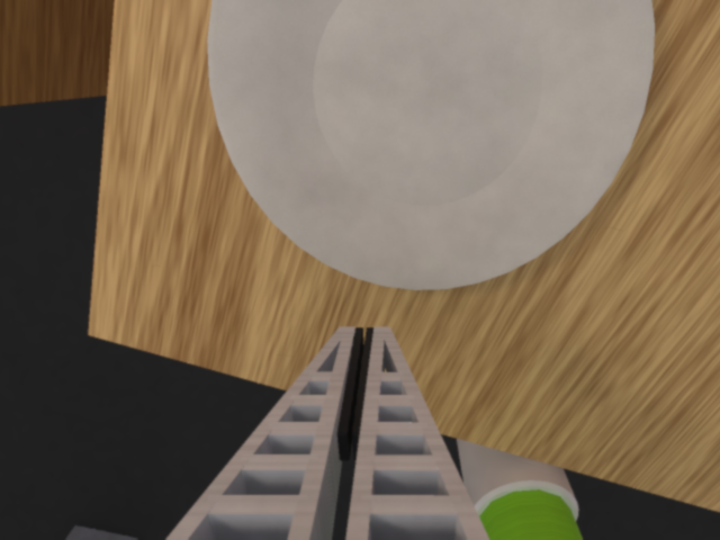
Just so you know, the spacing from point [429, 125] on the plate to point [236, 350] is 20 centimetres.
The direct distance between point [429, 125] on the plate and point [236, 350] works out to 20 centimetres.
